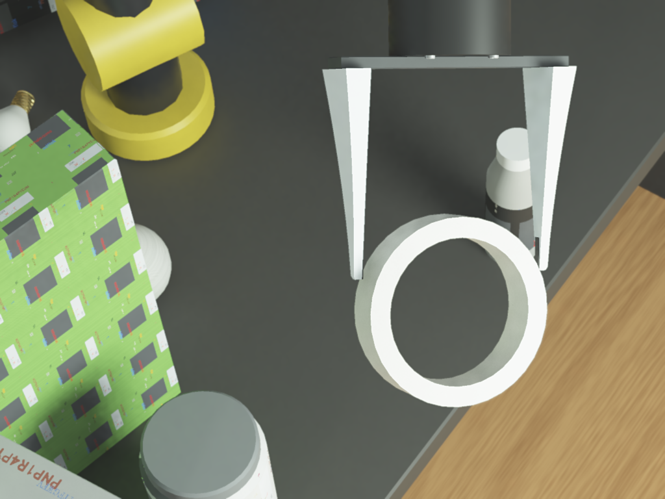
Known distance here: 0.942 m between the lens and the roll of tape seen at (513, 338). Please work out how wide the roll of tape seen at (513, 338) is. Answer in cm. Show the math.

Depth ≈ 94.2 cm (as stated)
Opposite edges: (364, 268), (537, 348)
Size in the image = √((537 − 364)² + (348 − 268)²) = 191 px
Focal length ≈ 1630 px
Physical size = depth × size in the image ÷ focal length = 94.2 × 191 ÷ 1630 = 11.0 cm
